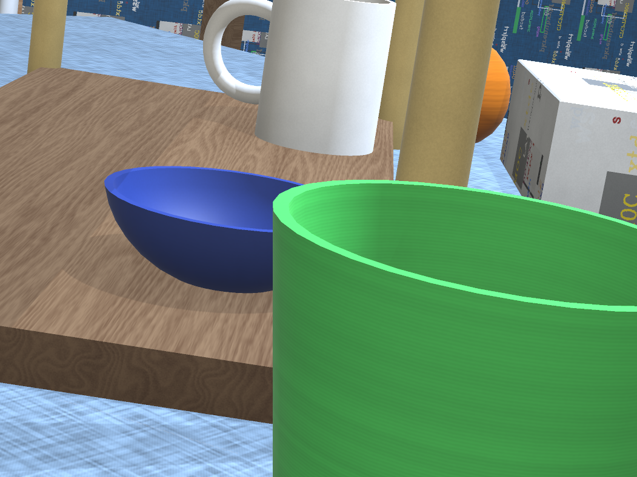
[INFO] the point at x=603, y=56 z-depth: 4.63 meters
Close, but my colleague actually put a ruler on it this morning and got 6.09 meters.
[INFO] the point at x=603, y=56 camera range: 6.09 meters
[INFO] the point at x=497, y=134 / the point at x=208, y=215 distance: 0.69 meters
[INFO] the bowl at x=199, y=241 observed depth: 0.6 meters
